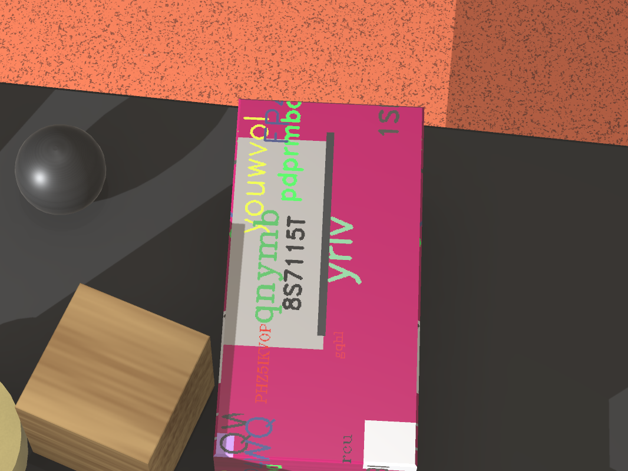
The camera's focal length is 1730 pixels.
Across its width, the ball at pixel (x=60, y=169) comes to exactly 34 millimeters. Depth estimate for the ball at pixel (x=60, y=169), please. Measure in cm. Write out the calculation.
Real span: about 3.4 cm (as stated)
Edge pixels: (16, 177), (104, 161)
Span in the image = sqrt((104 - 16)^2 + (177 - 161)^2) = 89 px
Depth = focal length * real span / span in the image = 1730 * 3.4 / 89 = 66.1 cm
